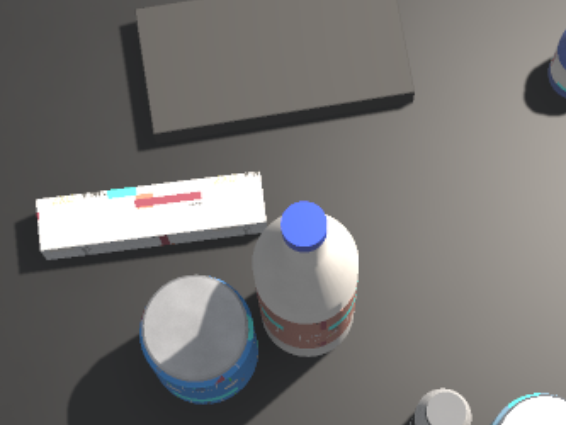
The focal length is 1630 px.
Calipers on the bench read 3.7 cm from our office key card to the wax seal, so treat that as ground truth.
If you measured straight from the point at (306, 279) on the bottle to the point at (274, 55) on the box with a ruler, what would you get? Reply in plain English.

That's roughly 30.6 cm.

